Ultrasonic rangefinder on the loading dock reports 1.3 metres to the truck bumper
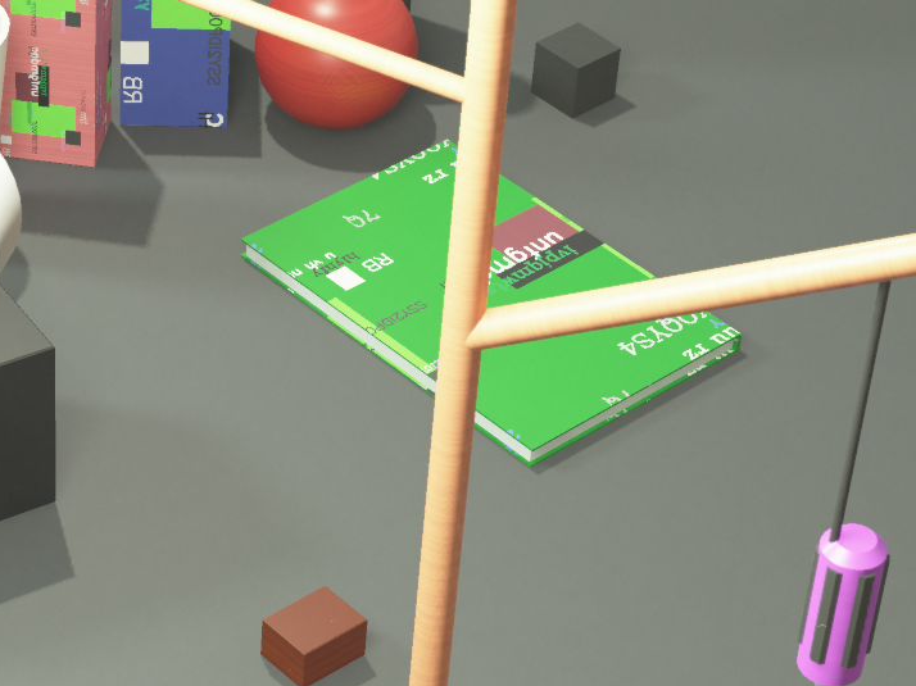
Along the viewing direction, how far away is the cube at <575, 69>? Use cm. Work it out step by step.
Physical size ~ 4.3 cm
Endpoints: (536, 46), (613, 94)
Size in the image = sqrt((613 - 536)**2 + (94 - 46)**2) = 91 px
Focal length ~ 3330 px
Depth = focal length * physical size / size in the image = 3330 * 4.3 / 91 = 157.4 cm
